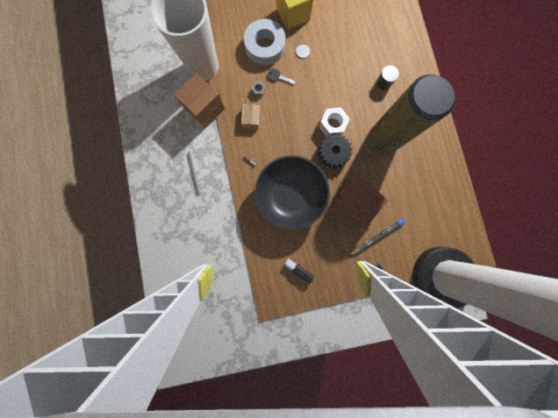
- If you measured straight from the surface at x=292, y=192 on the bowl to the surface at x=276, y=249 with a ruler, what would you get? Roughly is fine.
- 0.09 m
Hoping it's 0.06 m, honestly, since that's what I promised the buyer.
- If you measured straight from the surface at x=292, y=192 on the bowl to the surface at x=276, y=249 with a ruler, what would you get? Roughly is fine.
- 0.09 m
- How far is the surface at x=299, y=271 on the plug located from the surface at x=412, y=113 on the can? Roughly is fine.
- 0.25 m
